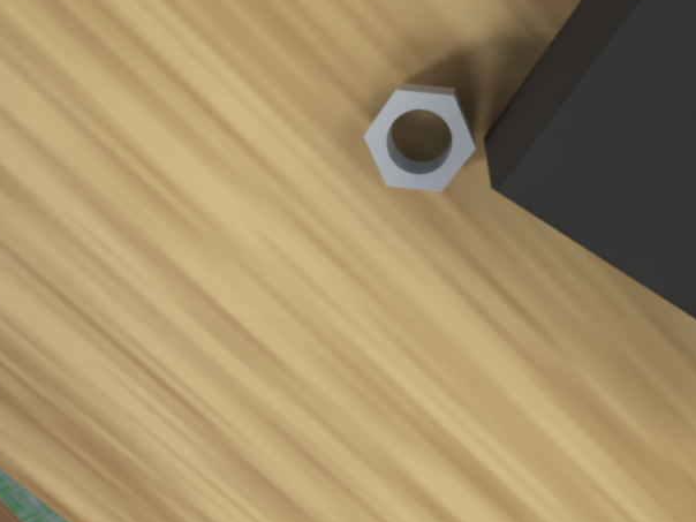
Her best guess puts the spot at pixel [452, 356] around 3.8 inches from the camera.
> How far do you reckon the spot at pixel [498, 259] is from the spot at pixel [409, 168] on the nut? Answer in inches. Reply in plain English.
Going straight from the spot at pixel [409, 168] on the nut to the spot at pixel [498, 259] covers 1 inch.
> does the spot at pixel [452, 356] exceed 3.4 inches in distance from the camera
yes
